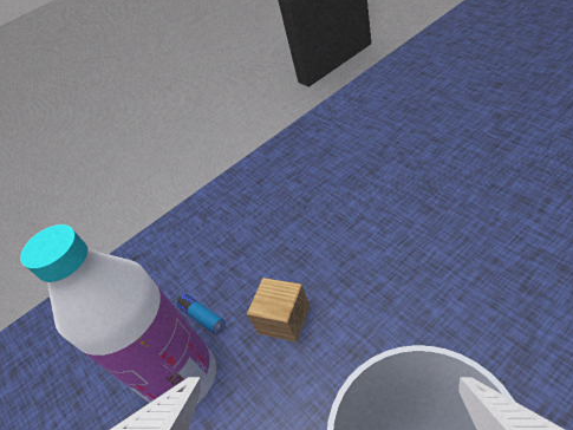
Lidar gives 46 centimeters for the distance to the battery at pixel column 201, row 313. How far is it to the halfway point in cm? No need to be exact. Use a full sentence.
That would be 23 centimeters.
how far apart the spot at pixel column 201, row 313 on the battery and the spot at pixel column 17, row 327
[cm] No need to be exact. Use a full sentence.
The straight-line distance between the spot at pixel column 201, row 313 on the battery and the spot at pixel column 17, row 327 is 24 centimeters.
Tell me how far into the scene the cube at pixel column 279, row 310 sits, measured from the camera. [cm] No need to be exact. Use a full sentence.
In camera coordinates, the cube at pixel column 279, row 310 has a depth of 41 centimeters.
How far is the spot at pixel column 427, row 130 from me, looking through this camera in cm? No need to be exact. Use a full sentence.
Measured from the camera, the spot at pixel column 427, row 130 is 59 centimeters away.
